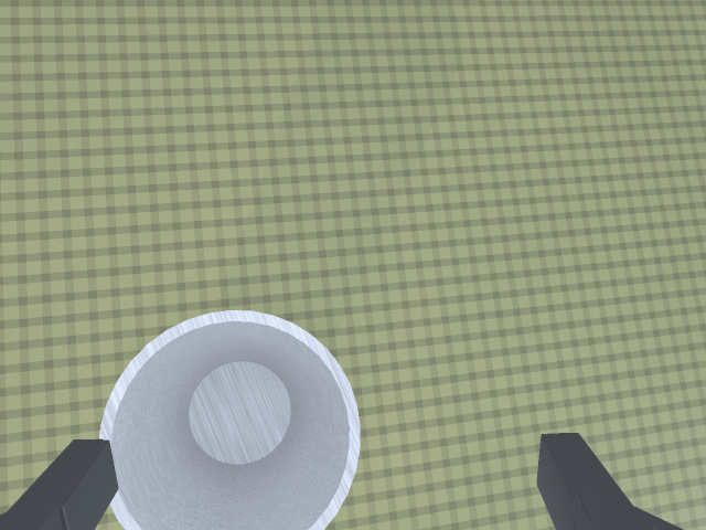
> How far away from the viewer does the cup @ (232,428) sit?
It's 229 millimeters away.
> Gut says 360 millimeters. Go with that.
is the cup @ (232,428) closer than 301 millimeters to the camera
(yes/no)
Yes
